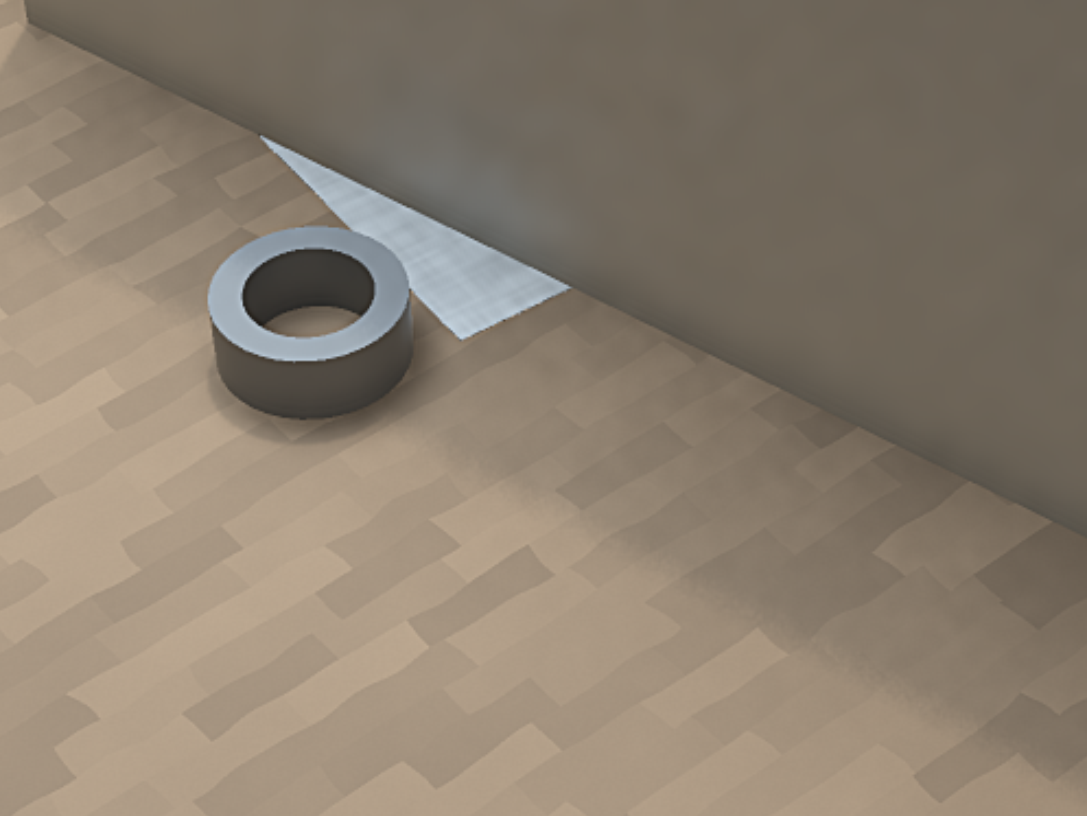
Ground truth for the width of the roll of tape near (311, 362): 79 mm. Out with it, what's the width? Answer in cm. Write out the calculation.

Real span: about 7.9 cm (given)
No estimate is needed, so the answer is 7.9 cm.
